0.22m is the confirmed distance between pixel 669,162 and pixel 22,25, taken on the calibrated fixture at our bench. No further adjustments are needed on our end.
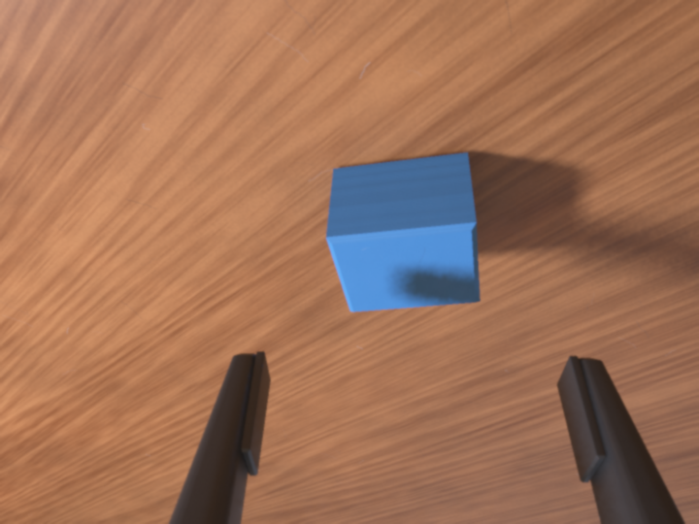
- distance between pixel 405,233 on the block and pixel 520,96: 0.06m
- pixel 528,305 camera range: 0.28m
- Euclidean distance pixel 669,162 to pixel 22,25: 0.22m
